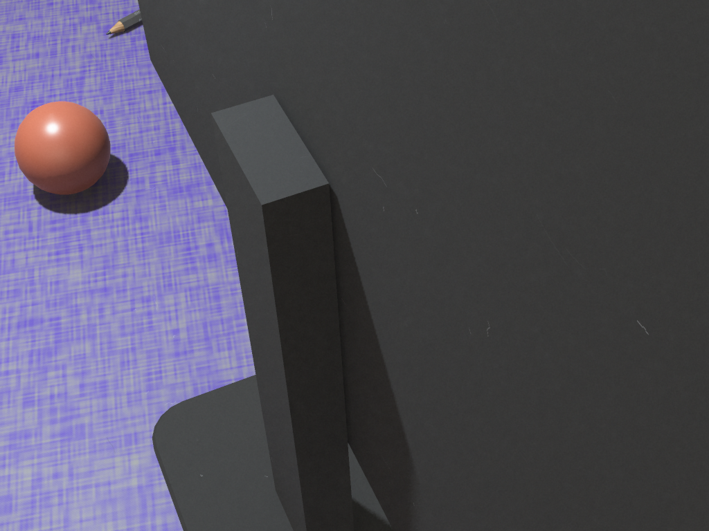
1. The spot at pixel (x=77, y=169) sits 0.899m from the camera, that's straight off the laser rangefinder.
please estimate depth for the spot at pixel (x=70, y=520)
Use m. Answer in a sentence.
The spot at pixel (x=70, y=520) is at a depth of 0.725 m.
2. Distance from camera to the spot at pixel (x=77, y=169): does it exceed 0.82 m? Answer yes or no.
yes
